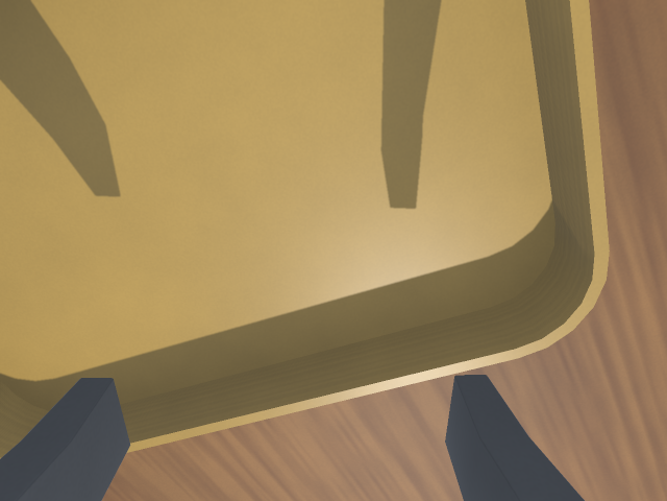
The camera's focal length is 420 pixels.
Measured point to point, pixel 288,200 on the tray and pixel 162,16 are 5.7cm apart.
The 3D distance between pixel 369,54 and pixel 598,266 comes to 8.1cm.
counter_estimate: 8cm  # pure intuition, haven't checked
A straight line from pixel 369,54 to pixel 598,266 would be 8.1cm long.
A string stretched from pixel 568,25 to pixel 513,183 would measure 4.5cm.
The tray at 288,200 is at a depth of 12.8cm.
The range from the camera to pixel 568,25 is 8.9cm.
